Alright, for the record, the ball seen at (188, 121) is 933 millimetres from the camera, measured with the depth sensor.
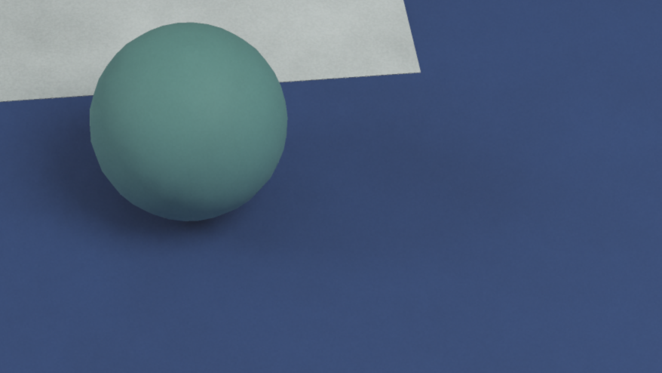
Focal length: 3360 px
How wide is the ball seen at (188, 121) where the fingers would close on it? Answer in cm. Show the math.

Depth ~ 93.3 cm (given)
Edge pixels: (90, 121), (286, 121)
Size in the image = 286 - 90 = 196 px
True size = depth * size in the image / focal length = 93.3 * 196 / 3360 = 5.4 cm
